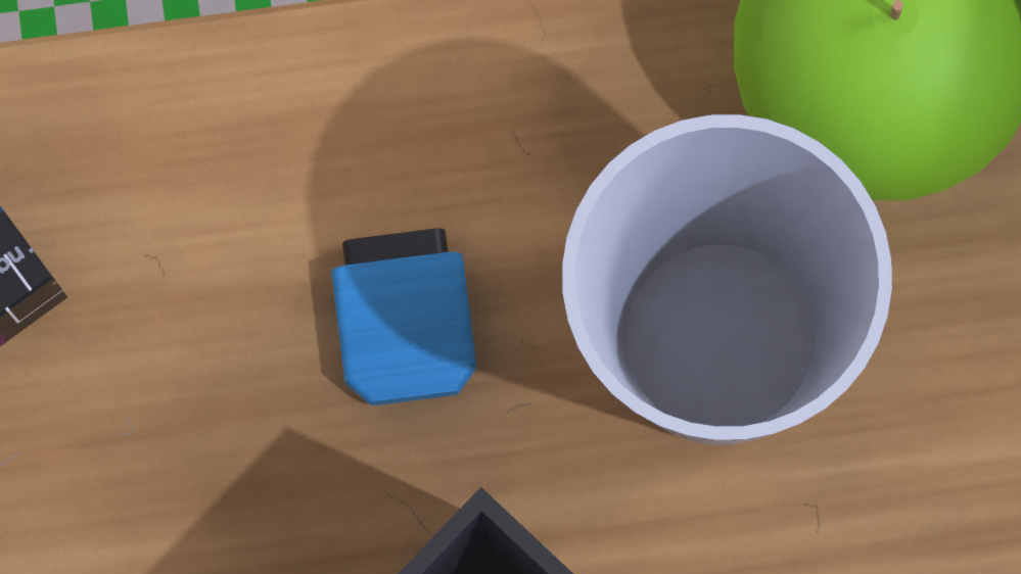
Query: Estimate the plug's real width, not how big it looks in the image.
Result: 3.2 cm
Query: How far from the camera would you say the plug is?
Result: 114.8 cm
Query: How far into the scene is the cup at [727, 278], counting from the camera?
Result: 115.7 cm
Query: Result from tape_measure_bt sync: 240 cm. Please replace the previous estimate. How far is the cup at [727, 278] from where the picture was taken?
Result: 240 cm
